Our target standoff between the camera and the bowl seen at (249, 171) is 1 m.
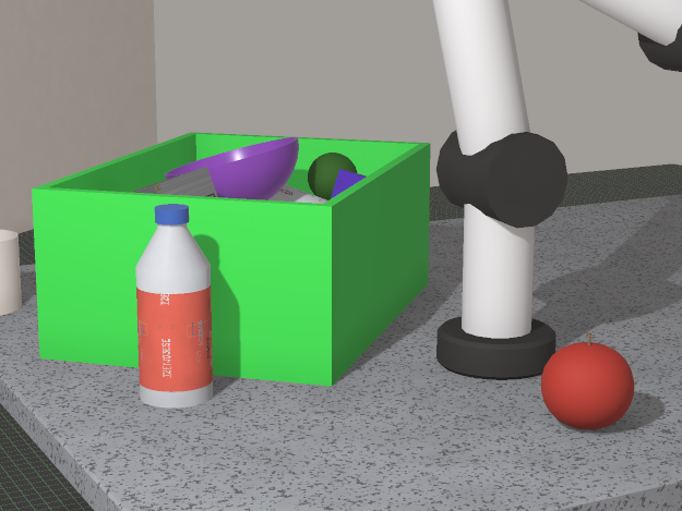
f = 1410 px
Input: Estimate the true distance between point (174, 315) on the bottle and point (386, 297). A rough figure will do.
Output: 0.3 m
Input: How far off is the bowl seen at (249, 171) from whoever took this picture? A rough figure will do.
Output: 1.5 m
